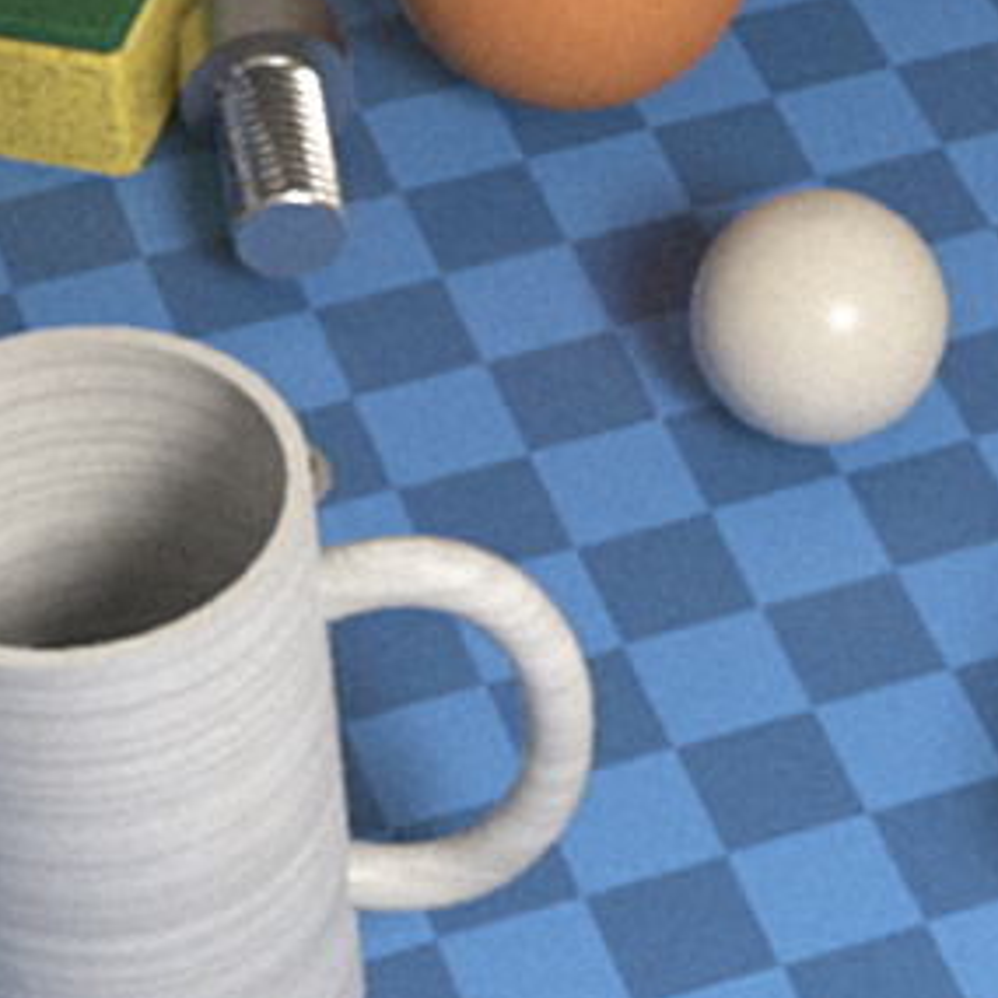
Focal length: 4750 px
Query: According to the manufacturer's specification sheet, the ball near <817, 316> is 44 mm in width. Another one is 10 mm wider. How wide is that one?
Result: 54 mm
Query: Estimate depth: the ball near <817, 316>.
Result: 820 mm
